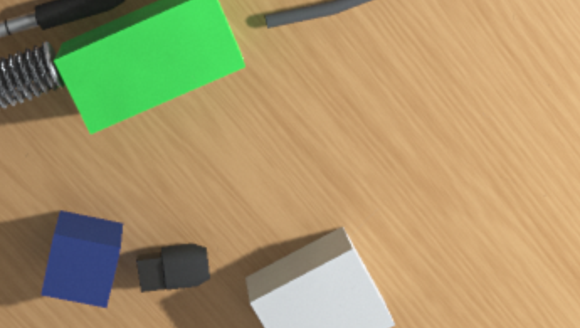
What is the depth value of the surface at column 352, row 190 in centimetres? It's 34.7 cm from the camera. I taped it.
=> The stated value is 34.7 cm.
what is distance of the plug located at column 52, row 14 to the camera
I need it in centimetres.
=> That's 31 cm.
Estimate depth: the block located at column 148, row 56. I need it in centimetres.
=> That's 29.9 cm.
